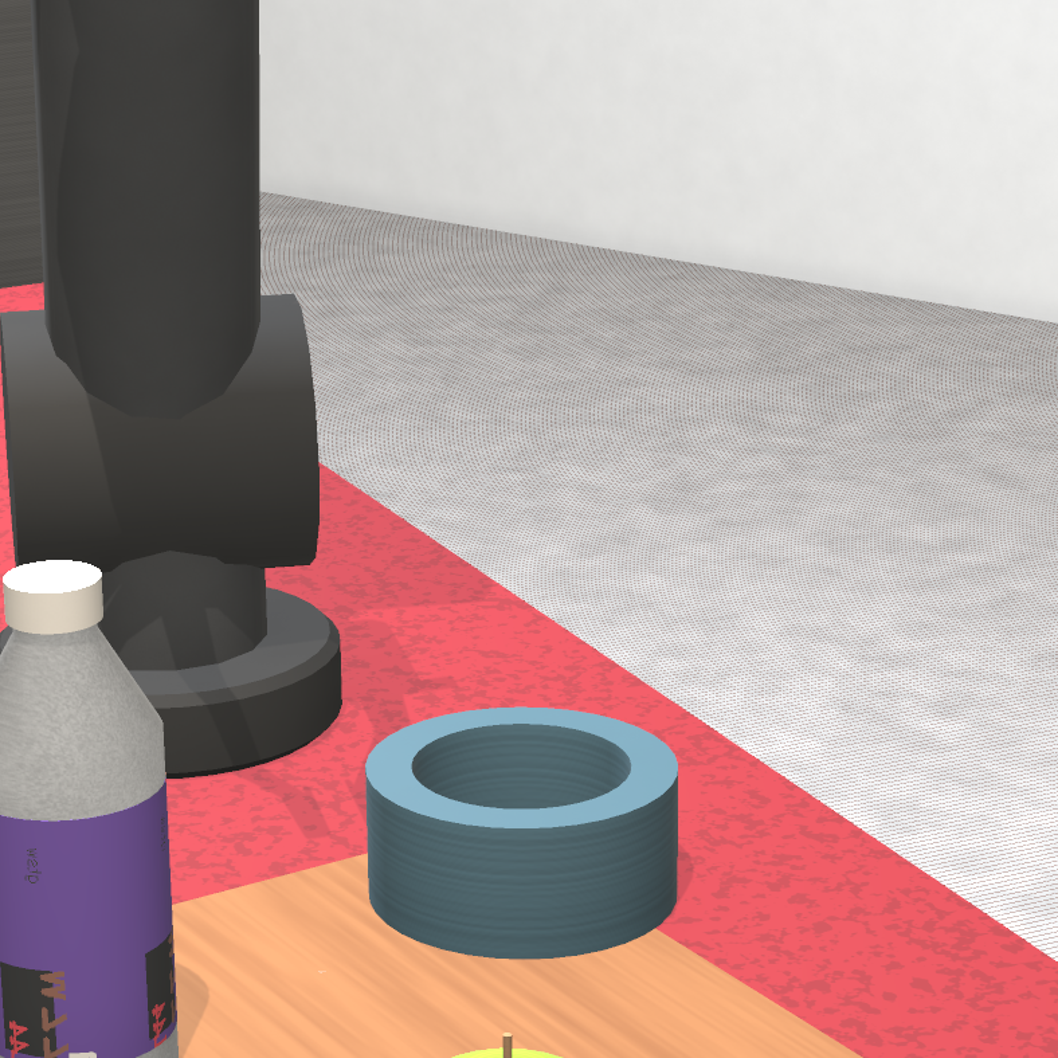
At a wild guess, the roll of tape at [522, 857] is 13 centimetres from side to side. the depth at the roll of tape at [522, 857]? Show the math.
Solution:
True size: about 10.5 cm
Endpoints: (367, 833), (677, 833)
Size in the image = 677 - 367 = 310 px
Focal length: about 3300 px
Depth = focal length * true size / size in the image = 3300 * 10.5 / 310 = 111.8 cm
